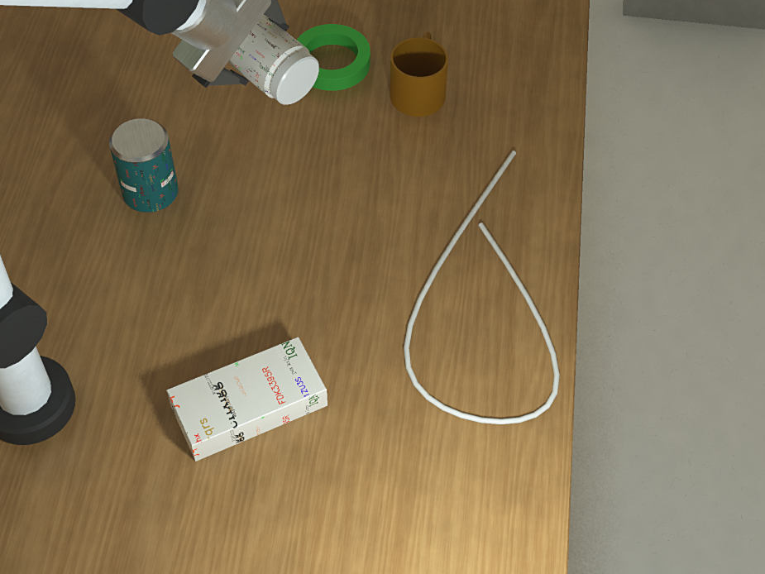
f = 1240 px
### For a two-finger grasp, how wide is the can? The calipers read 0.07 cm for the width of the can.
It looks closer to 0.07 metres, so I'd double-check that 0.07 cm.

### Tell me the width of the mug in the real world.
0.08 metres.

